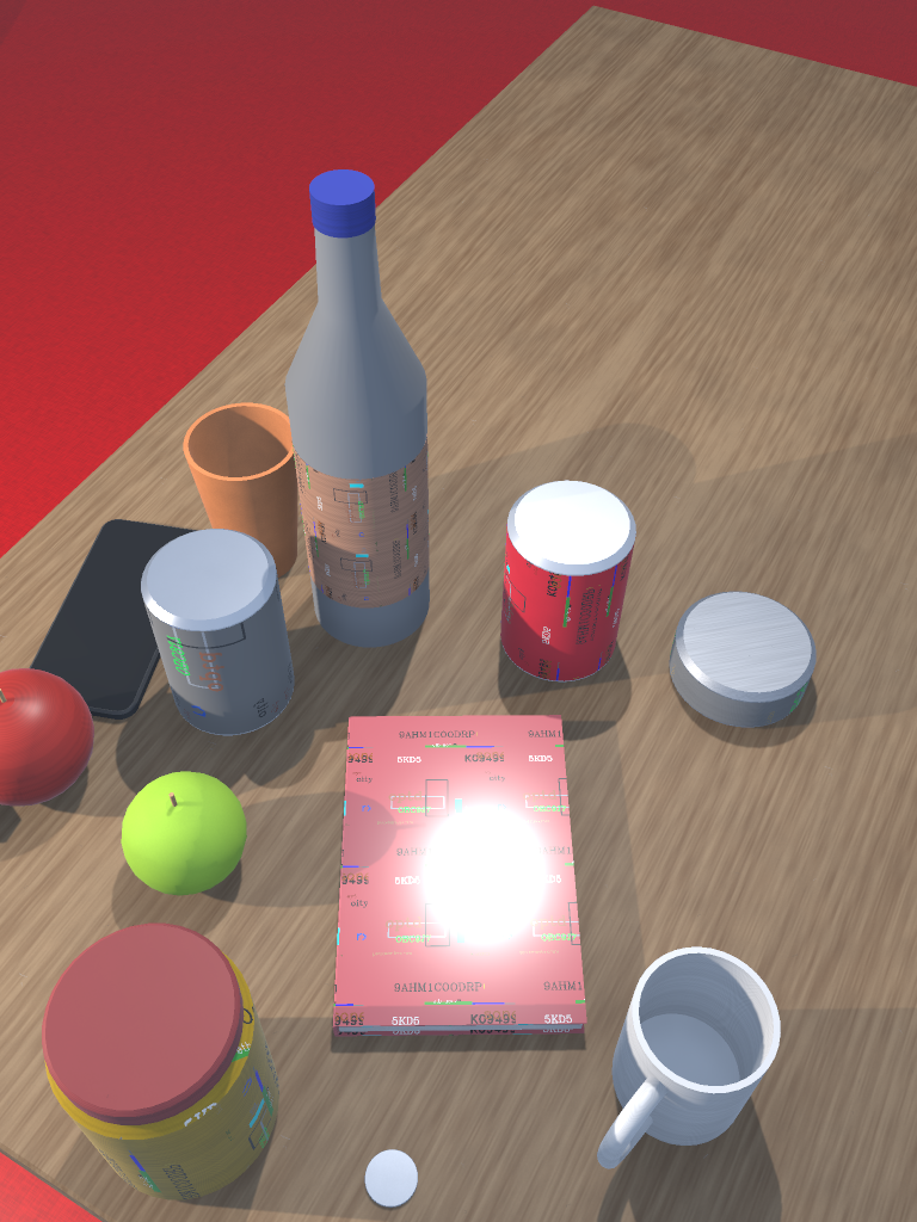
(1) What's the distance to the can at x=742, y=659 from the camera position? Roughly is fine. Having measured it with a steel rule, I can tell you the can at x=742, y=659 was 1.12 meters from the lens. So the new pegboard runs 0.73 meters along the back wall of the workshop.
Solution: 1.12 meters
